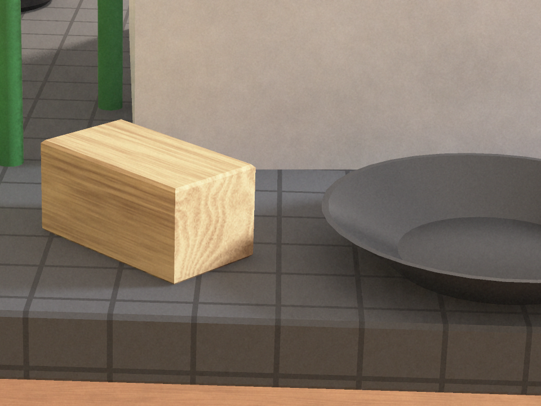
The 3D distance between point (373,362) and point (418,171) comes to 0.13 m.
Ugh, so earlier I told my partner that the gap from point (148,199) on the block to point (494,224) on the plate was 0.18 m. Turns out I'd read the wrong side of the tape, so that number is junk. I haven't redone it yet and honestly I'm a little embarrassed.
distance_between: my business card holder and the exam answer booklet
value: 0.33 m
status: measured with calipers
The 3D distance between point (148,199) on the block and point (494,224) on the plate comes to 0.16 m.
